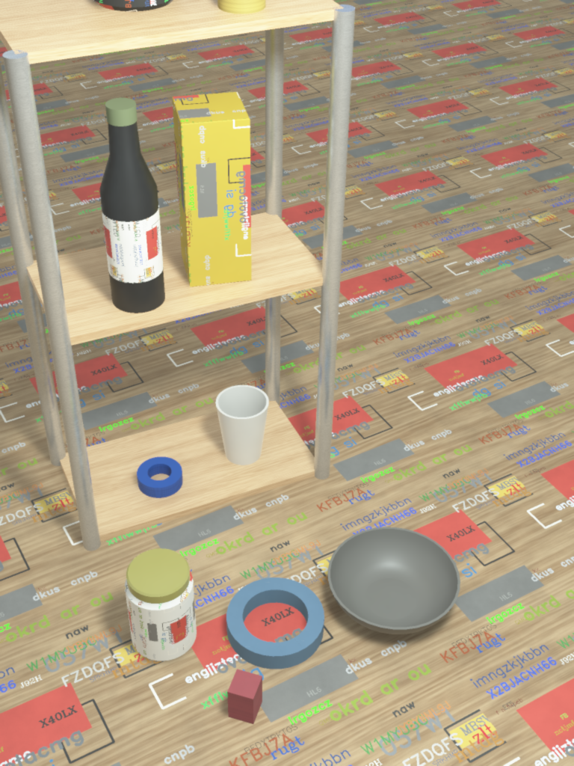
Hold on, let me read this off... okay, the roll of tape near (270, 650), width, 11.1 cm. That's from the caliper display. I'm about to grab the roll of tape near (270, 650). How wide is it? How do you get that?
Physical size ≈ 11.1 cm (from the question)
So the width is 11.1 cm.
